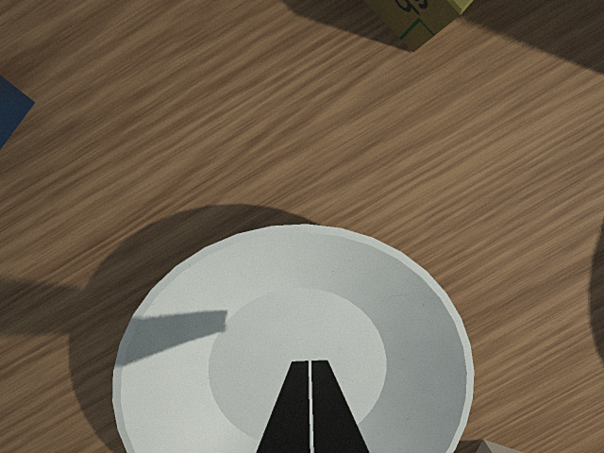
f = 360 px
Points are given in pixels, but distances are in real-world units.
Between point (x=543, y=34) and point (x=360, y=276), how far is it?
12 centimetres
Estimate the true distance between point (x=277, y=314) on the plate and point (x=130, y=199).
7.6 centimetres
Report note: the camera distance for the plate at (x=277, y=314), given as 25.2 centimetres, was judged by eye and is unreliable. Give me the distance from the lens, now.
15.6 centimetres
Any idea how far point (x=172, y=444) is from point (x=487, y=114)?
18.9 centimetres
